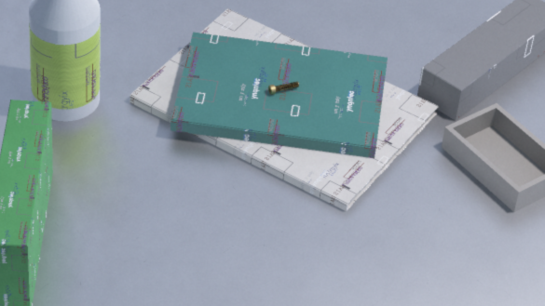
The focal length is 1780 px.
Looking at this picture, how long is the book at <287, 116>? Maybe 0.19 m.
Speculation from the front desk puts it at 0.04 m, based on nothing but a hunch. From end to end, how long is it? close to 0.19 m
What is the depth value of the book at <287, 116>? It's roughly 1.64 m from the lens.
